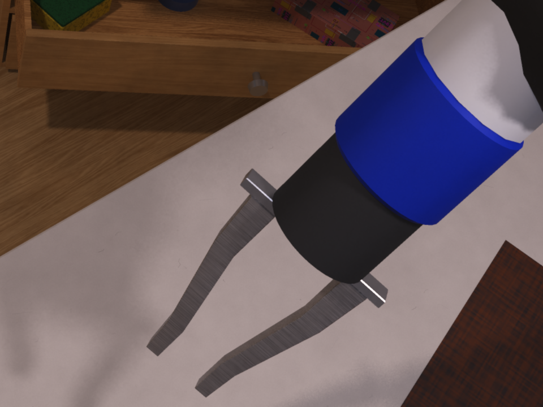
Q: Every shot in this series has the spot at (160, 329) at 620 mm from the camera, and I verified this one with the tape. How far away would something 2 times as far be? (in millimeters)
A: 1240 mm.
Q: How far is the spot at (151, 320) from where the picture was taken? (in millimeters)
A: Roughly 771 mm.
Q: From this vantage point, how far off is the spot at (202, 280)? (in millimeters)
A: Roughly 602 mm.
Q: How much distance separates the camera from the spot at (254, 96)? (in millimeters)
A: Roughly 1522 mm.
